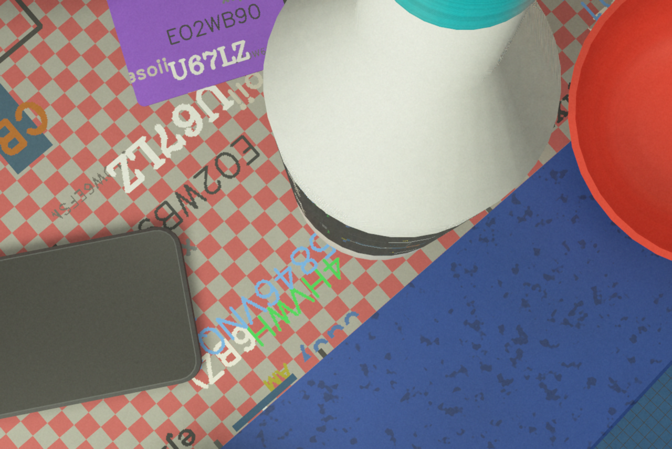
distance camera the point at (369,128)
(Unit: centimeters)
21.3cm.
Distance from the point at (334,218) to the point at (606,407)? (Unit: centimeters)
20.3cm.
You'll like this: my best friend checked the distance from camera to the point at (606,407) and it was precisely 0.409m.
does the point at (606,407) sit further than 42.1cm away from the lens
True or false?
False.
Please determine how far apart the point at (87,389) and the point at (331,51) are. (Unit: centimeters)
24.6cm.
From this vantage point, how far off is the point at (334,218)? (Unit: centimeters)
27.2cm.
